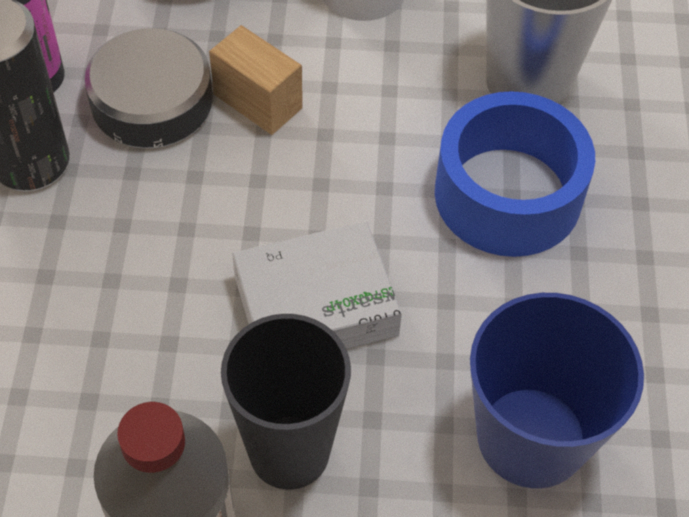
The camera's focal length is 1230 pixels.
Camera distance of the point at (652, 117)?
About 862 millimeters.

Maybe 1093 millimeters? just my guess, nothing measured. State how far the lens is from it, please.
Roughly 862 millimeters from the viewpoint.

